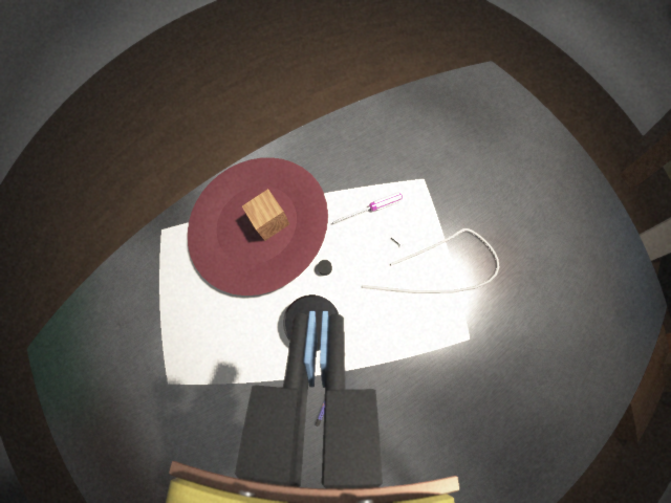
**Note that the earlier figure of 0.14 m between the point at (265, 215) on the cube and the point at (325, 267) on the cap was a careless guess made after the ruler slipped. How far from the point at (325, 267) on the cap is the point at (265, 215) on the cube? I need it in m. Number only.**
0.125

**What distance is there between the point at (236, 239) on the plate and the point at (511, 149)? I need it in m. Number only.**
0.645

